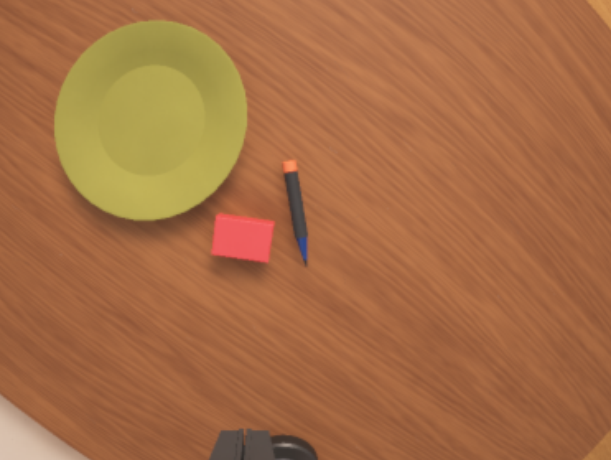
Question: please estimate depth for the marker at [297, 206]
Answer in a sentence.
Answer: The marker at [297, 206] has a depth from the camera of 42.3cm.

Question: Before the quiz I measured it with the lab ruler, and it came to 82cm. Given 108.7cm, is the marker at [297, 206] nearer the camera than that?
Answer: yep

